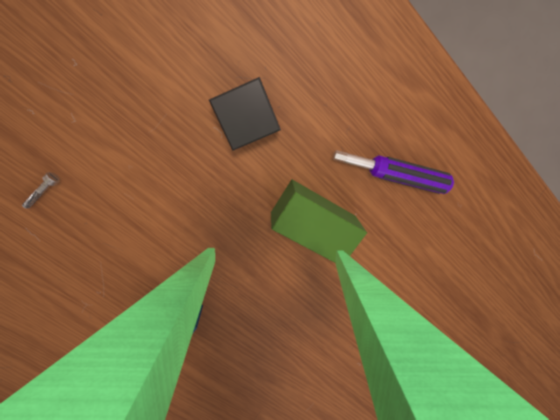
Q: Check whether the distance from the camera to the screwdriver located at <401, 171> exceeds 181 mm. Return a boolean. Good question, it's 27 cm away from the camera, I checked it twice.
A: True.
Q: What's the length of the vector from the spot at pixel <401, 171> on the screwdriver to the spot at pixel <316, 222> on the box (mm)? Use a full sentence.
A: The direct distance between the spot at pixel <401, 171> on the screwdriver and the spot at pixel <316, 222> on the box works out to 84 mm.
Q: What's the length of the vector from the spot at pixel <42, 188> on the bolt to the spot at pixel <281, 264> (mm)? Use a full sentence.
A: The distance from the spot at pixel <42, 188> on the bolt to the spot at pixel <281, 264> is 219 mm.
